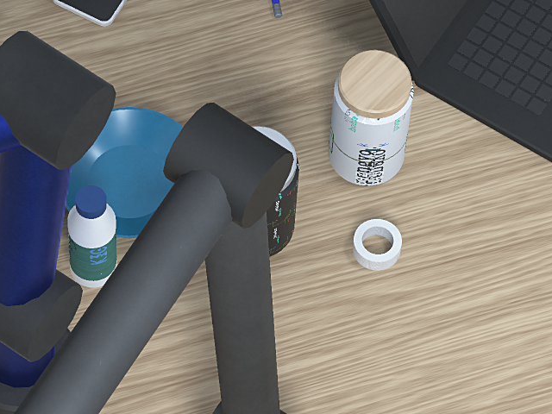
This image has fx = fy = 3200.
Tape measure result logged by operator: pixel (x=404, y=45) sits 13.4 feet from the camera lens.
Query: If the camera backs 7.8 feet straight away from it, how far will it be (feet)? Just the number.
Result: 21.2
